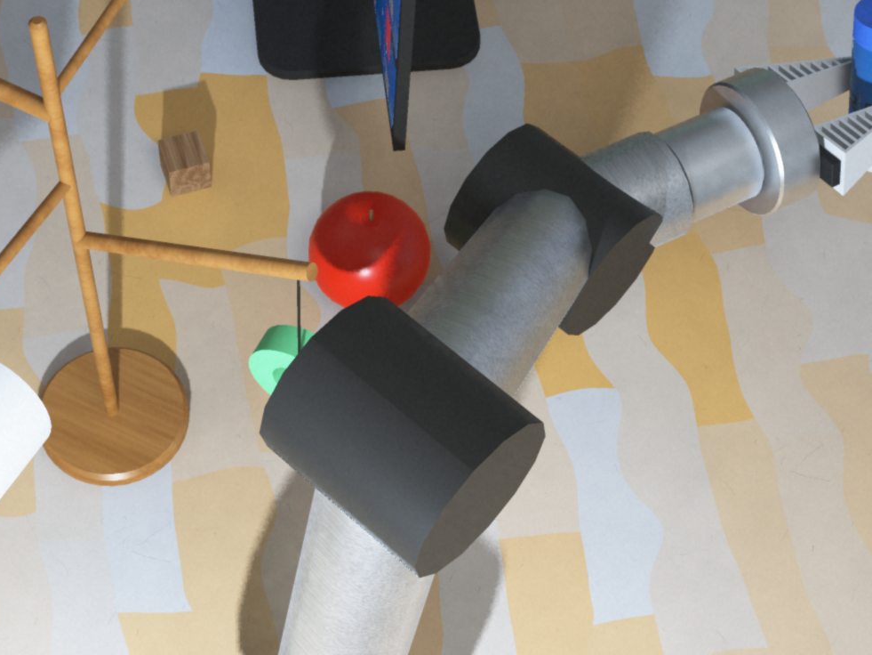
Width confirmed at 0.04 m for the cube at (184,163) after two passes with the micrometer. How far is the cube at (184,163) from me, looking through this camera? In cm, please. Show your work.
Physical size = 4.0 cm (given)
Opposite edges: (161, 169), (207, 157)
Size in the image = √((207 - 161)² + (169 - 157)²) = 48 px
Focal length ≈ 1830 px
Depth = focal length × physical size / size in the image = 1830 × 4.0 / 48 = 152.5 cm
